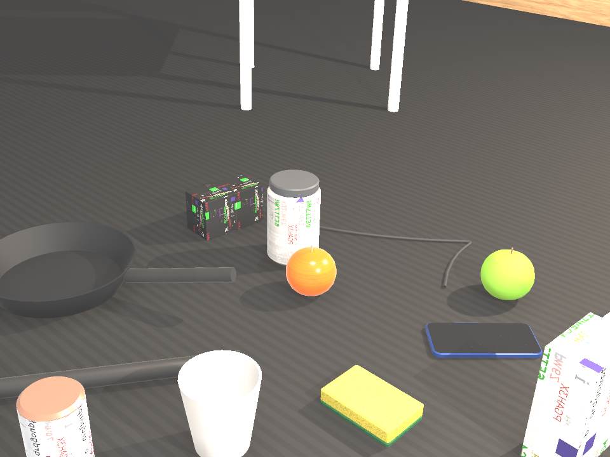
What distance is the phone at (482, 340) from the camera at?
Close to 102.5 centimetres.
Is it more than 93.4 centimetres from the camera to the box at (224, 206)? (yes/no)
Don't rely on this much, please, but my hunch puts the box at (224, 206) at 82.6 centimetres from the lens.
yes
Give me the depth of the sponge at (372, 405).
87.9 centimetres.
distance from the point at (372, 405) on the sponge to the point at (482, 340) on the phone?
Looks like 23 centimetres.
